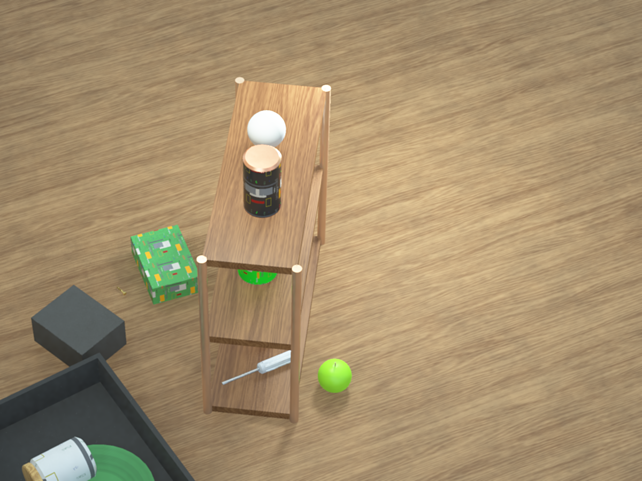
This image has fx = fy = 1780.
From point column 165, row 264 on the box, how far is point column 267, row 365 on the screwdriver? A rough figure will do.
Around 0.3 meters.
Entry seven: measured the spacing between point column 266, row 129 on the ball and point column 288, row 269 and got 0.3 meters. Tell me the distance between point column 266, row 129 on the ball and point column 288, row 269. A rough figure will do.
That's given as 0.3 meters.
